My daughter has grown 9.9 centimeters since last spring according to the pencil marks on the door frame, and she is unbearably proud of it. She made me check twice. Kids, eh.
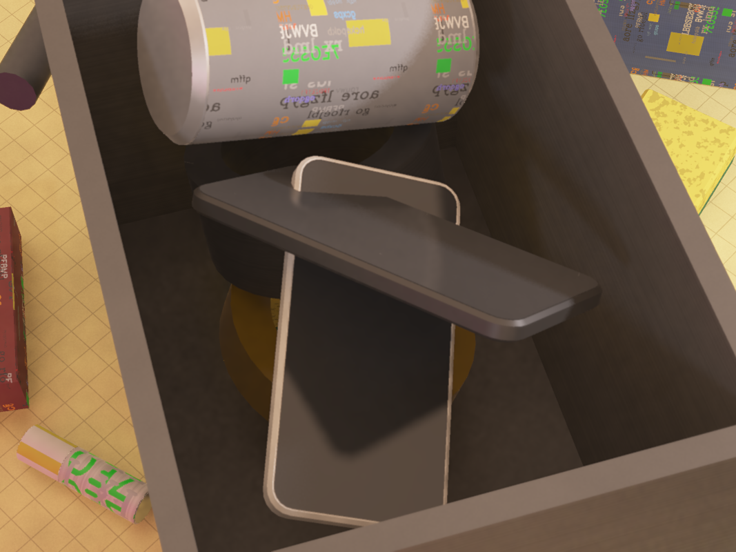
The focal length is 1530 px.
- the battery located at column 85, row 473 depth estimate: 68.7 centimeters
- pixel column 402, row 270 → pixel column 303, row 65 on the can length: 9.8 centimeters
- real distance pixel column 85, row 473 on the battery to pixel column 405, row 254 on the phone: 23 centimeters
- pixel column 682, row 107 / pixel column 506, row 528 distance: 38.2 centimeters
